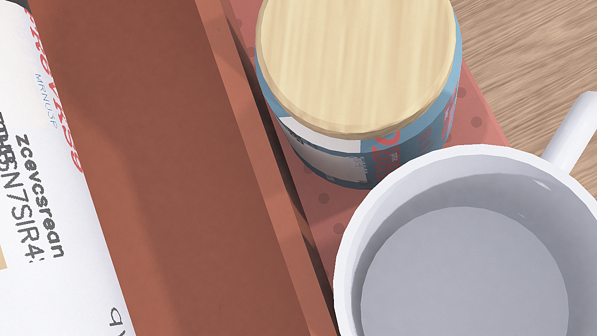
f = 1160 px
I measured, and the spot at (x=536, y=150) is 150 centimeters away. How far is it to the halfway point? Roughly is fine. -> 75 centimeters.
